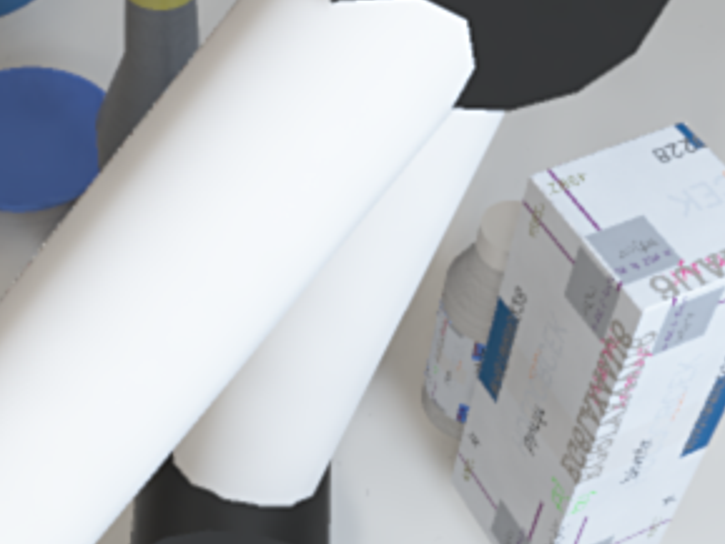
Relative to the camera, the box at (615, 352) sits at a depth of 506 mm.
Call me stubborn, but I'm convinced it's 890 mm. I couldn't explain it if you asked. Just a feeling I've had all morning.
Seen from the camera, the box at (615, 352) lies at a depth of 506 mm.
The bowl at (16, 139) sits 788 mm from the camera.
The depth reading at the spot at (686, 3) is 918 mm.
